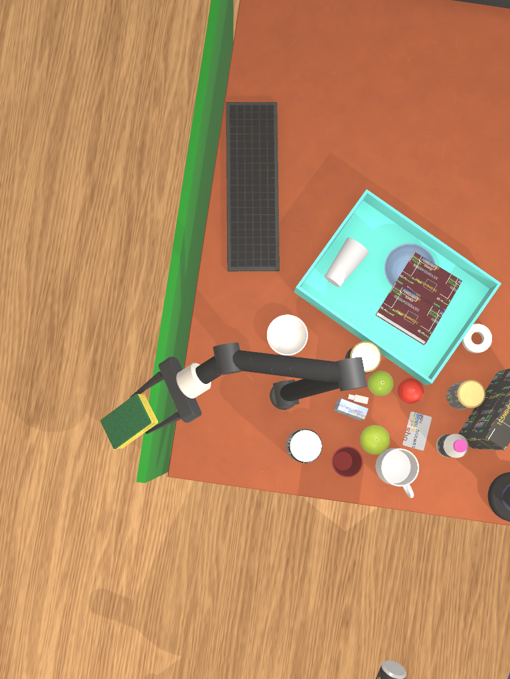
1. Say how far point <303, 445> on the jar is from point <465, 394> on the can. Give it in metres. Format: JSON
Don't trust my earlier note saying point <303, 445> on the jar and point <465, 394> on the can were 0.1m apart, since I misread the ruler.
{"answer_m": 0.4}
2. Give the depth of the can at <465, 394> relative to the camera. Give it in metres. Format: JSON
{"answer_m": 2.2}
